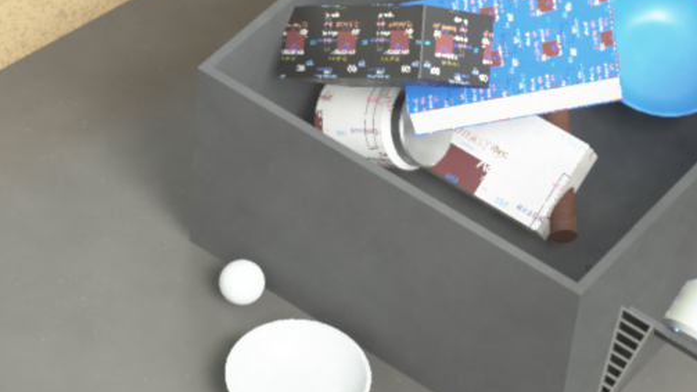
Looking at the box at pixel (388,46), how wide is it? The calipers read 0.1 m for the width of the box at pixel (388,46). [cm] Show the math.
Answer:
Physical size: about 10.0 cm (from the question)
So the width is 10.0 cm.
